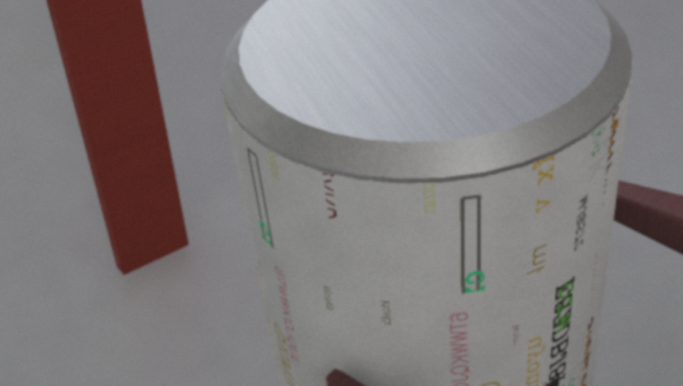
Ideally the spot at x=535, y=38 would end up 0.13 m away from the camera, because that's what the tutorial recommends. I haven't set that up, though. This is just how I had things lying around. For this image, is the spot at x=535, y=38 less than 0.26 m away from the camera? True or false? true
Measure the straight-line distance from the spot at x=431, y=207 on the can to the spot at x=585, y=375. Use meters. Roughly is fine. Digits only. 0.07
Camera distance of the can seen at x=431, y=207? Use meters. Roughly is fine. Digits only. 0.15
